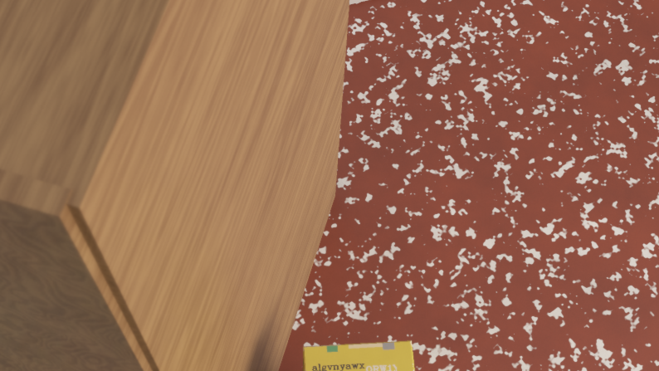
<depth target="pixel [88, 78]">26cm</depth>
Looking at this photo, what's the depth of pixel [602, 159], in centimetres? approx. 91cm
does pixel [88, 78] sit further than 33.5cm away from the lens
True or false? false
